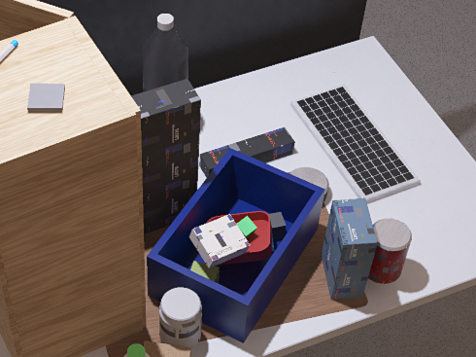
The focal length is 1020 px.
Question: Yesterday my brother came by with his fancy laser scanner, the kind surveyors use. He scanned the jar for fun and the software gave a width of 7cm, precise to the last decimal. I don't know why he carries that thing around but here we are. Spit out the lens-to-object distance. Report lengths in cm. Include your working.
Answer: Physical size = 7.0 cm (as stated)
Opposite edges: (159, 318), (201, 318)
Size in pixels = 201 - 159 = 42 px
Distance from the camera = focal length · physical size / size in pixels = 1020 · 7.0 / 42 = 170.0 cm
